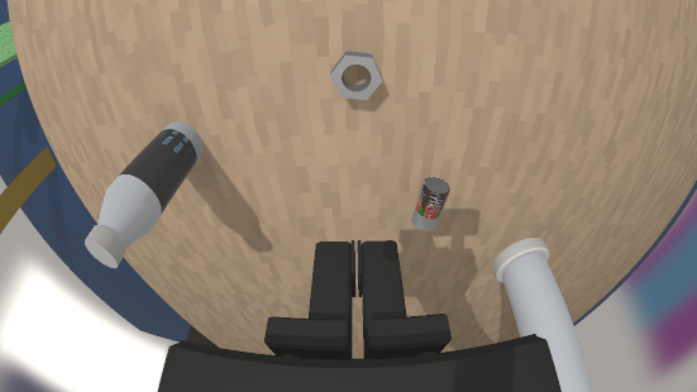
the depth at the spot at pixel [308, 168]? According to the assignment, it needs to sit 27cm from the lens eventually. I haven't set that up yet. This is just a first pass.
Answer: 24.8cm
